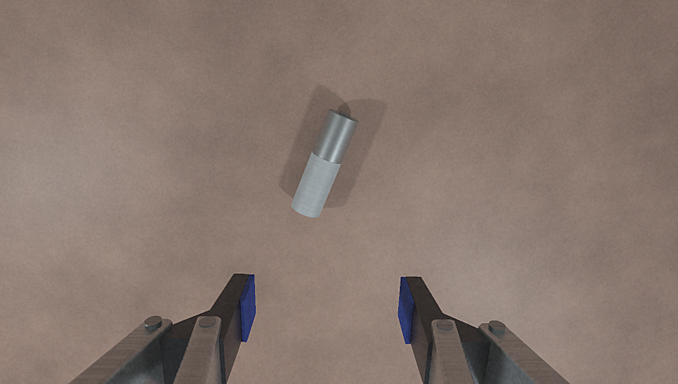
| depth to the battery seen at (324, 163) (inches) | 10 |
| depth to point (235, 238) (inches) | 11.5 |
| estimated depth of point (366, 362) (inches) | 12.9 |
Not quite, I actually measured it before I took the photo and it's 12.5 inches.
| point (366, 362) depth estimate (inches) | 12.5 |
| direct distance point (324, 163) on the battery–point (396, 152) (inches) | 2.1 |
